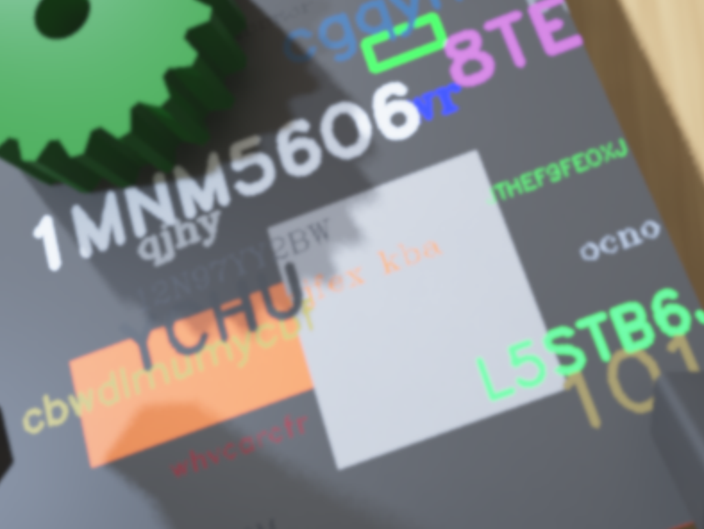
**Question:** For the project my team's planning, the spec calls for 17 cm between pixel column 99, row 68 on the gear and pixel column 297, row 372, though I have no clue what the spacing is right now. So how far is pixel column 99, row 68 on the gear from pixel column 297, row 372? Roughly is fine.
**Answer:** 5 cm

